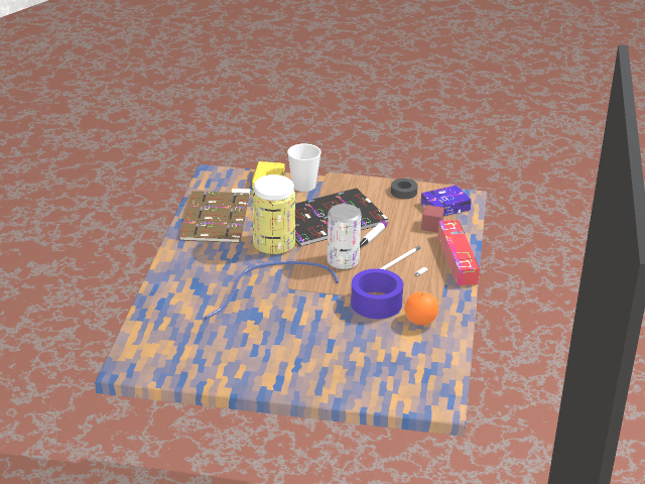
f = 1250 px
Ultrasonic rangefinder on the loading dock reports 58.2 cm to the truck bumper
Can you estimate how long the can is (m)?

0.13

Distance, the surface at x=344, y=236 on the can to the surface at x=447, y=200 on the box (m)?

0.33

